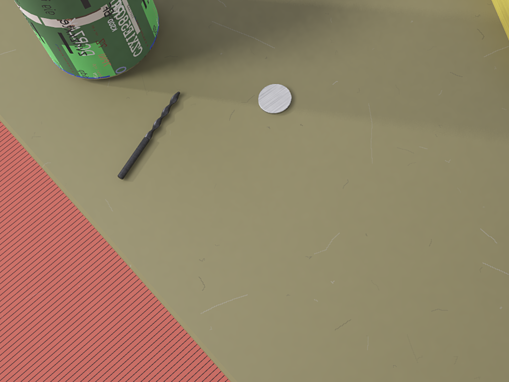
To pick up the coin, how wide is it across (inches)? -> 0.7 inches
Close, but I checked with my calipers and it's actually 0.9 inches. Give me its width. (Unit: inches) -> 0.9 inches
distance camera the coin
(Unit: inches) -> 22.1 inches
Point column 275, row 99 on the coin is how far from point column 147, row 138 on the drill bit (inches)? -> 3.6 inches
